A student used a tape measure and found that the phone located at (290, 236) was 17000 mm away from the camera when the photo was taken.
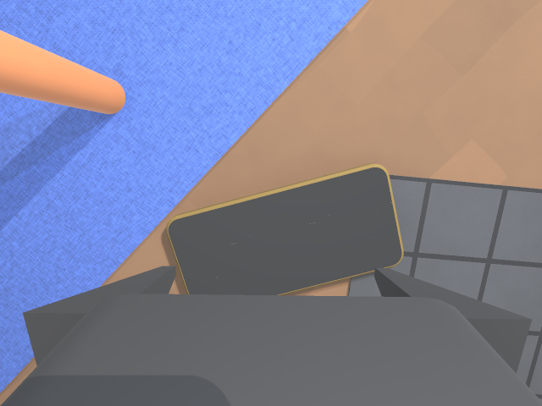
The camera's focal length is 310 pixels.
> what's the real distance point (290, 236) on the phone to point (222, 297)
Roughly 122 mm
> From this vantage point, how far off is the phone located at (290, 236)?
I think there's been a mix-up: it looks like 197 mm, not 17000 mm.
